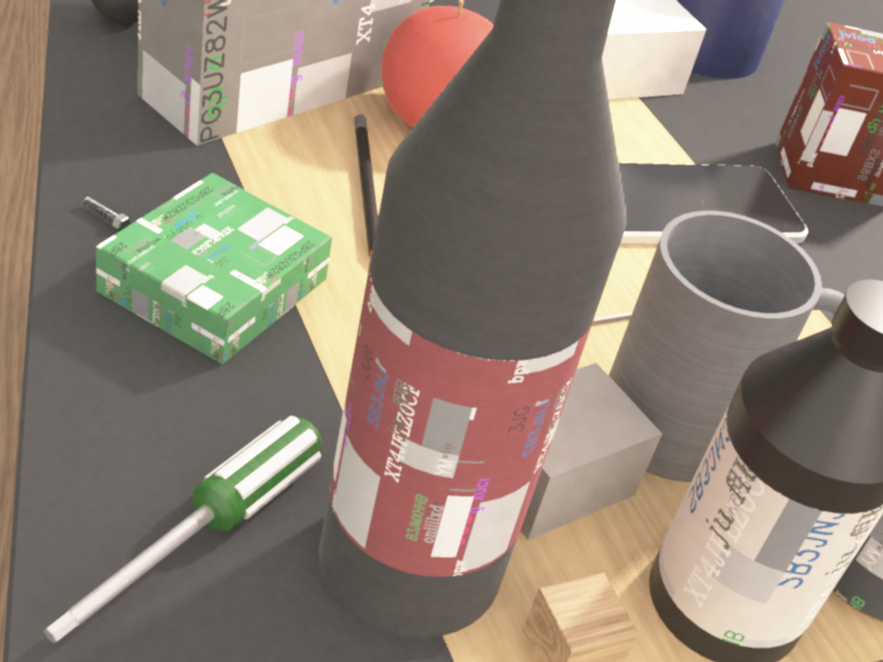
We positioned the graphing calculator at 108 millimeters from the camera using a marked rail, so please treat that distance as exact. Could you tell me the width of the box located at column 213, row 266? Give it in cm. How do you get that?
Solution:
Depth ≈ 57.6 cm
Opposite edges: (138, 220), (290, 308)
Apparent size = sqrt((290 - 138)^2 + (308 - 220)^2) = 176 px
Focal length ≈ 1210 px
Real size = depth * apparent size / focal length = 57.6 * 176 / 1210 = 8.4 cm
